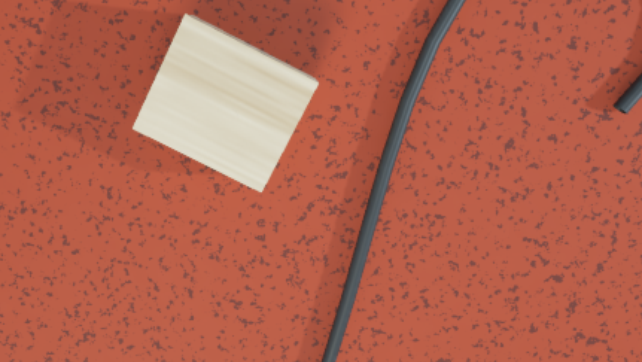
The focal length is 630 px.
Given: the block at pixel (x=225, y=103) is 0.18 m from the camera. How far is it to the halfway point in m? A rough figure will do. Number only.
0.09
